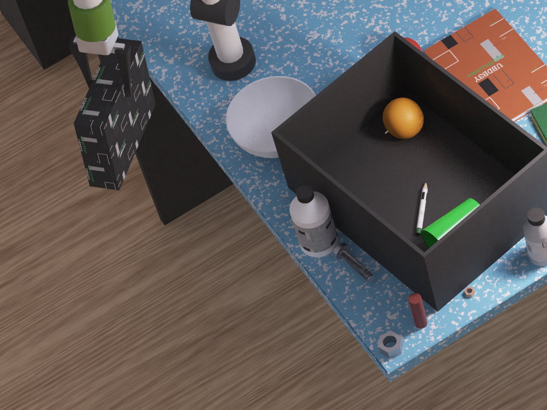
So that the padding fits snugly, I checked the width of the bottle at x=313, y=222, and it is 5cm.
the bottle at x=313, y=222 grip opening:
5cm
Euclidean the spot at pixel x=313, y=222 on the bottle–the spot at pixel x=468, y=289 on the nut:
22cm
